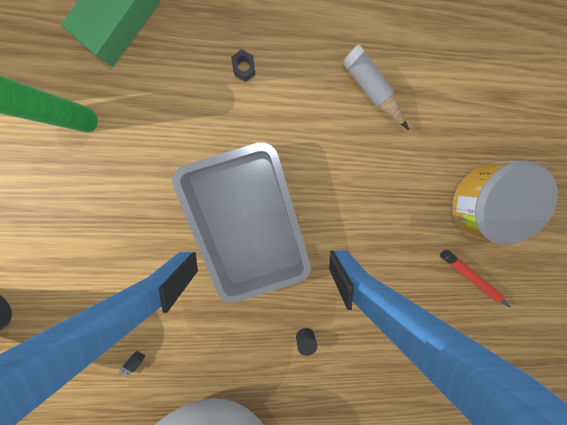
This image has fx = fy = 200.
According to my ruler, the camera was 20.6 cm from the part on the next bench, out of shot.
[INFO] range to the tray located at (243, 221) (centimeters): 21.4
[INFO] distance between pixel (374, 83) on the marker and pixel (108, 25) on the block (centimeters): 22.2
